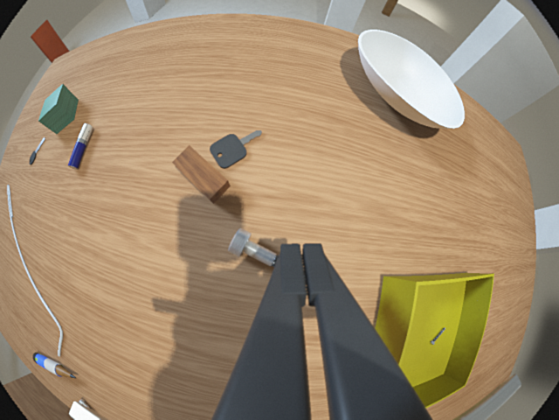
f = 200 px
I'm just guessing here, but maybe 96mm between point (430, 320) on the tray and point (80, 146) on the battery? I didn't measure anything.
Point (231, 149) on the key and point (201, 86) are 87mm apart.
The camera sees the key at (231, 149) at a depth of 156mm.
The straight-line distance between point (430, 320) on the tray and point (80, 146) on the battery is 406mm.
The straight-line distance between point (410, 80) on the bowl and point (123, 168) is 357mm.
